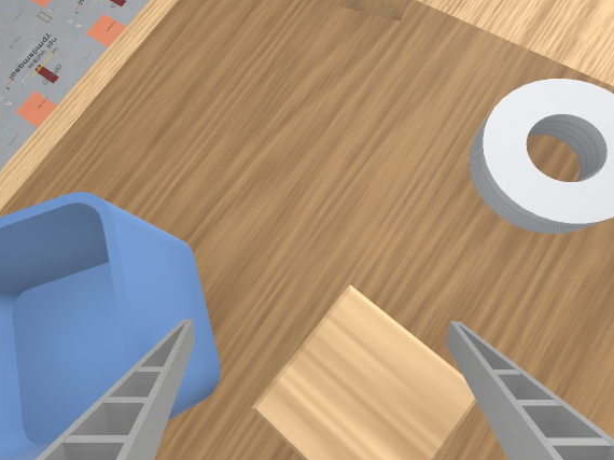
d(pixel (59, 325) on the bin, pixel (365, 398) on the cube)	153 millimeters
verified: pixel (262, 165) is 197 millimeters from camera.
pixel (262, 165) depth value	197 millimeters
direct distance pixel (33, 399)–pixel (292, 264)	137 millimeters
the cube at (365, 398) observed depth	120 millimeters
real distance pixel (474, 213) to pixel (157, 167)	163 millimeters
